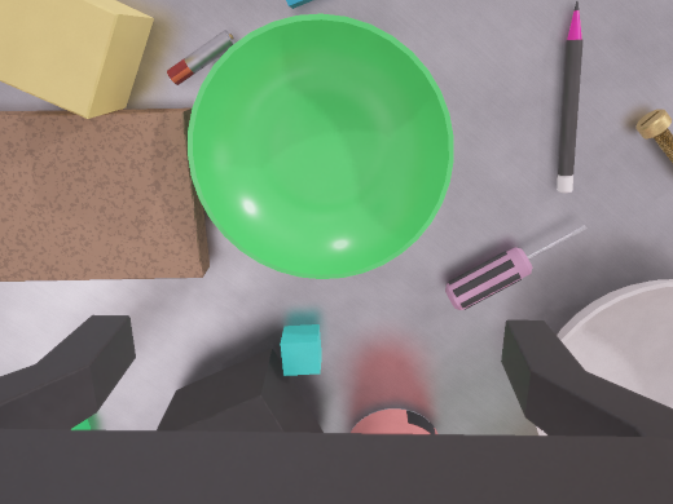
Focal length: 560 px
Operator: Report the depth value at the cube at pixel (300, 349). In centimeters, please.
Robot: Roughly 38.8cm from the viewpoint.
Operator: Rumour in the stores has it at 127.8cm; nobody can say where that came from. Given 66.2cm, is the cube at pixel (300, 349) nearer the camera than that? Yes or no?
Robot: yes
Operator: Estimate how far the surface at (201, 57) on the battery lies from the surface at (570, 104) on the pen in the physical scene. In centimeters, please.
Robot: 22.6cm
